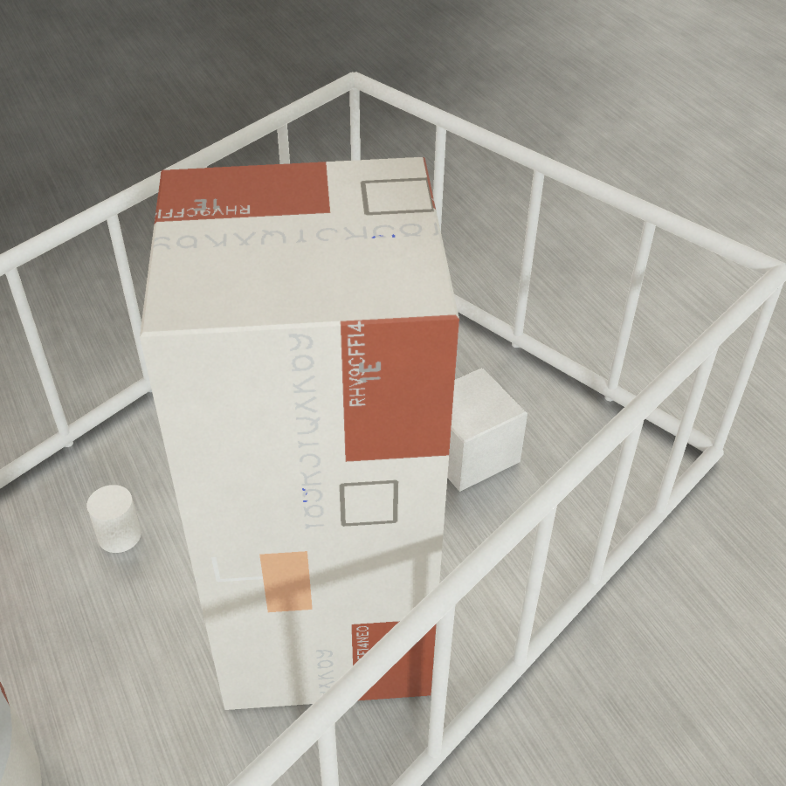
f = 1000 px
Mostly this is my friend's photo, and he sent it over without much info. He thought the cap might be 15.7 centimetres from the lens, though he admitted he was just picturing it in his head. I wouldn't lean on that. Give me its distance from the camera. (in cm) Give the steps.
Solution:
Physical size: about 2.8 cm
Endpoints: (104, 486), (125, 550)
Apparent size = sqrt((125 - 104)^2 + (550 - 486)^2) = 67 px
Distance from the camera = focal length * physical size / apparent size = 1000 * 2.8 / 67 = 41.8 cm
